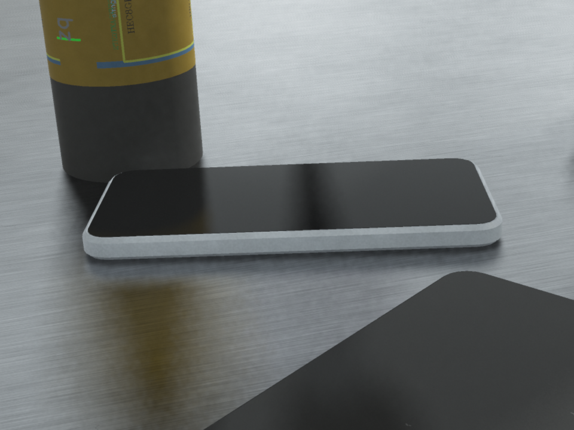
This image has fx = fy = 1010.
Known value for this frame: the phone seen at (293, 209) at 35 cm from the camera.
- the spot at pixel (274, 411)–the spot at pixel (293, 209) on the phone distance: 12.4 cm
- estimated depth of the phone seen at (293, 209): 35 cm
